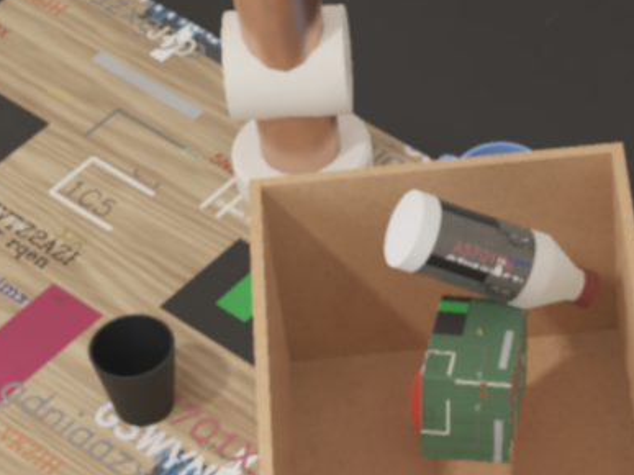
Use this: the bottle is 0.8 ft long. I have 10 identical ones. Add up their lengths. 8 ft
